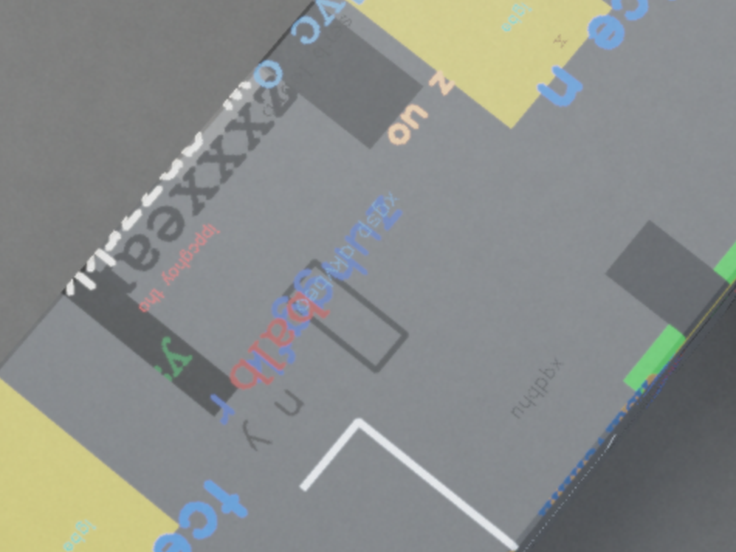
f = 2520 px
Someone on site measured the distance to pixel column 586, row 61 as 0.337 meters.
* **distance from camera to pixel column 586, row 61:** 0.337 meters
